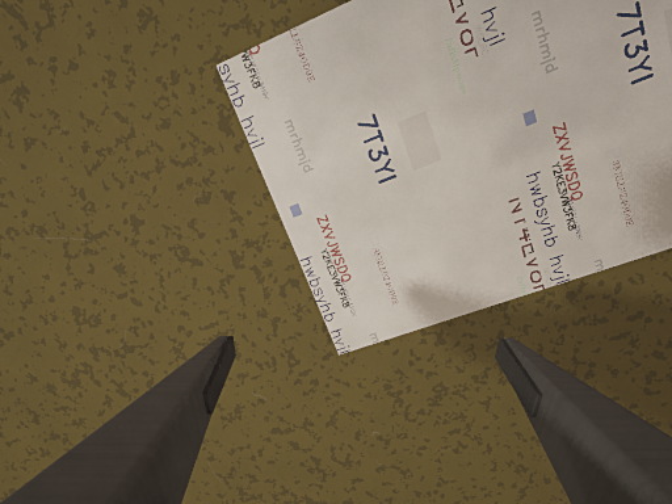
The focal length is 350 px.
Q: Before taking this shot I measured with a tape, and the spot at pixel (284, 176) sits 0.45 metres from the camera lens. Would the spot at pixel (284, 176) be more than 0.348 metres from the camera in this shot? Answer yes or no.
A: Yes.
